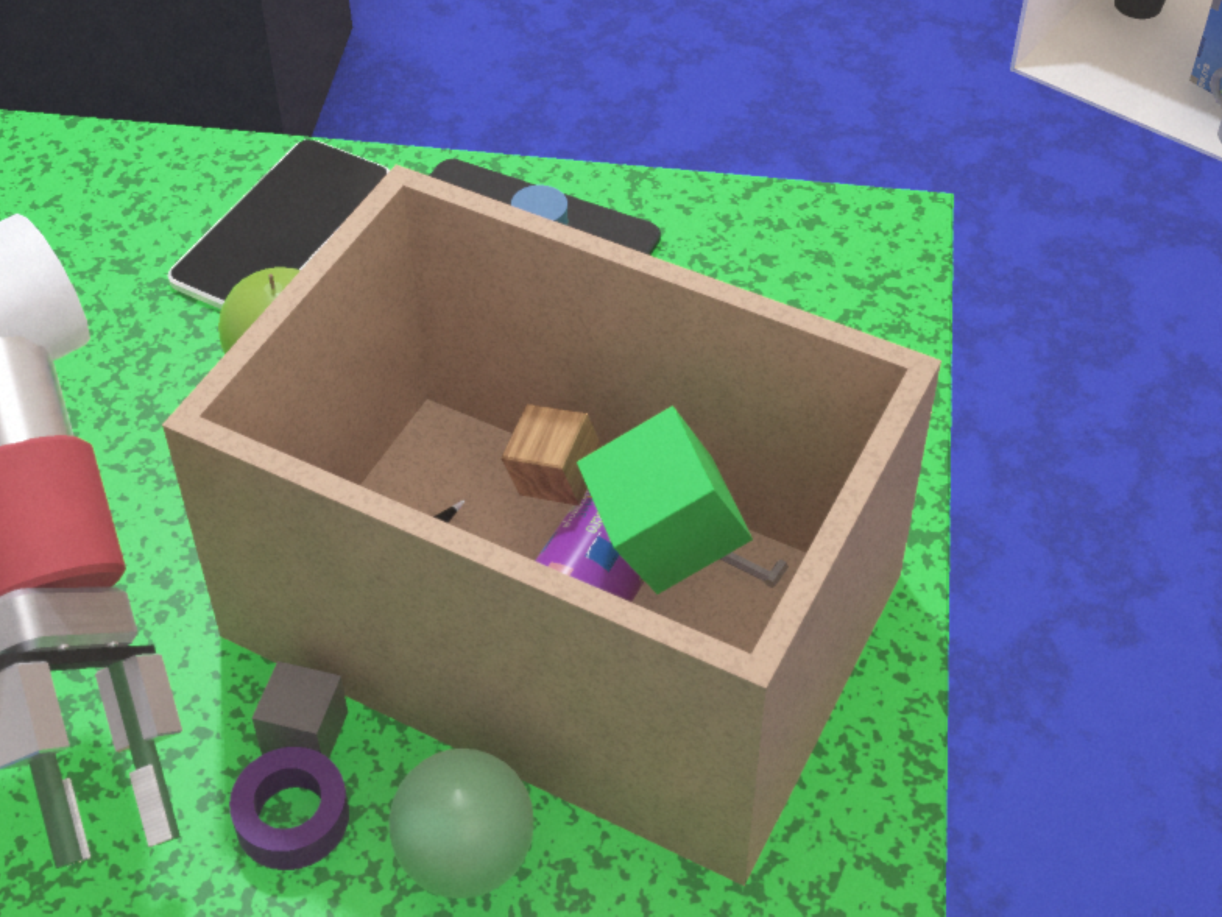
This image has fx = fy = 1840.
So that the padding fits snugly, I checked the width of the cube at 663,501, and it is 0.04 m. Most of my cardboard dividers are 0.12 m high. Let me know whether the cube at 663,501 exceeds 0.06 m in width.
No
